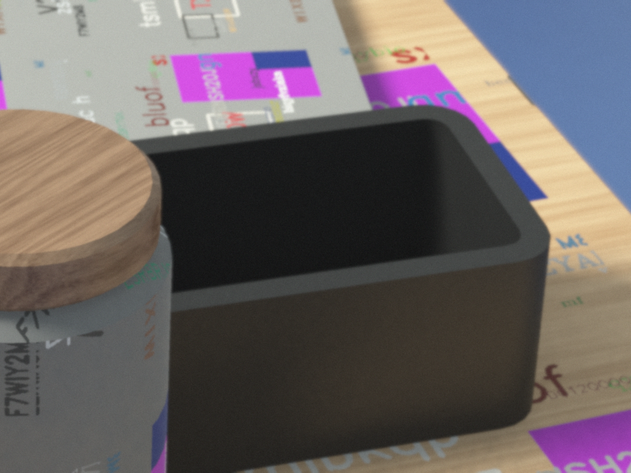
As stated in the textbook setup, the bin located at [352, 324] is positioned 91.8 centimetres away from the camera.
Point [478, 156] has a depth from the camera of 97.6 centimetres.
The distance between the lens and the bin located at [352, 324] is 91.8 centimetres.
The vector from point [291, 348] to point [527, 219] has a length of 8.8 centimetres.
